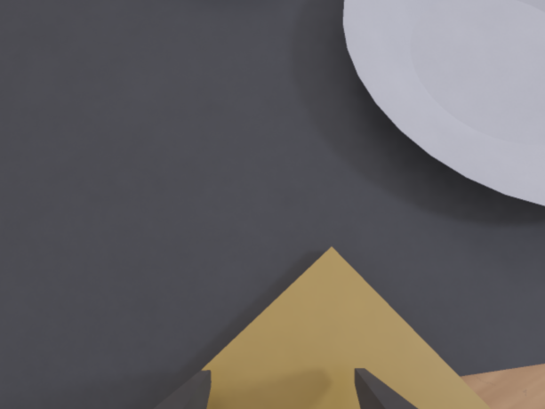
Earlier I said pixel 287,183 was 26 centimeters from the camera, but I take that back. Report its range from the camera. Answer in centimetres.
around 13.7 cm

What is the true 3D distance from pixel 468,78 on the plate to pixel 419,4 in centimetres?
around 4.8 cm

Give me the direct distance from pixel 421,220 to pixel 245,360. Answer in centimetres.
around 8.4 cm

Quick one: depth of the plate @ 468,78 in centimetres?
around 15.7 cm

